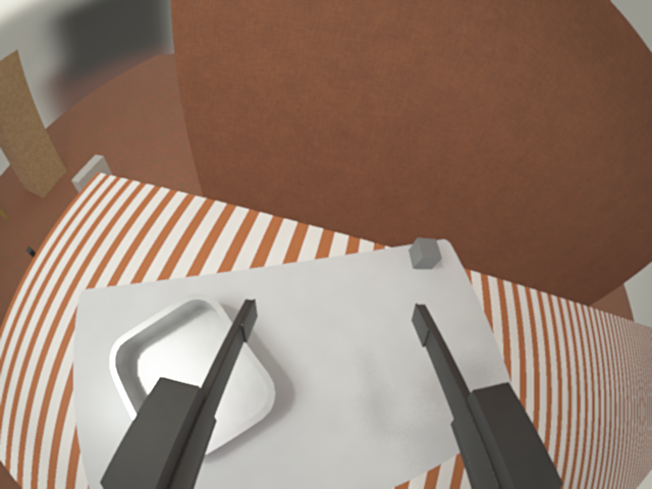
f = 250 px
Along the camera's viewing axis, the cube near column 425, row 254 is 11.1 in out.
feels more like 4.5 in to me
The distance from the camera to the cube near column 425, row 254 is 11.1 in.
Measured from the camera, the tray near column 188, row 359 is 7.9 in away.
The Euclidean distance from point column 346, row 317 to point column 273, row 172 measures 19.7 in.
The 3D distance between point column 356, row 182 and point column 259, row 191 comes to 11.3 in.
